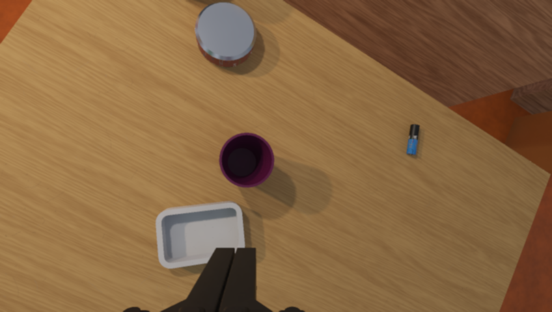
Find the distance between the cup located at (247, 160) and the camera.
43.7 cm
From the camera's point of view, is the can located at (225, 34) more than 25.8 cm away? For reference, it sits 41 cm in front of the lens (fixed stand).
yes
